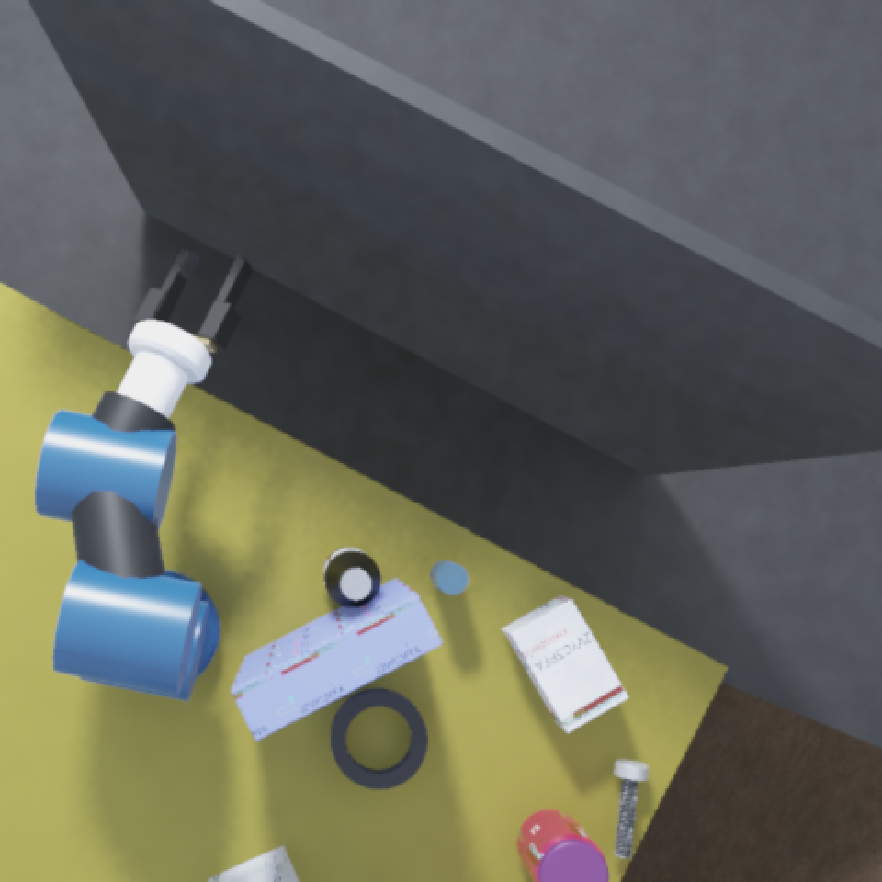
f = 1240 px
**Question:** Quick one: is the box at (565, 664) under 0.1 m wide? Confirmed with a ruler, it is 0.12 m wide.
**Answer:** No.

